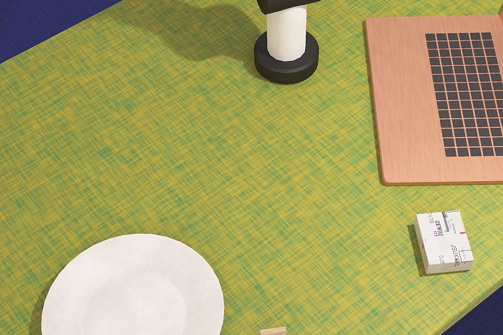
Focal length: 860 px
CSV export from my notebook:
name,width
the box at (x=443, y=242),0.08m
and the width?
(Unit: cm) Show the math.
Real size ≈ 8.0 cm (given)
So the width is 8.0 cm.
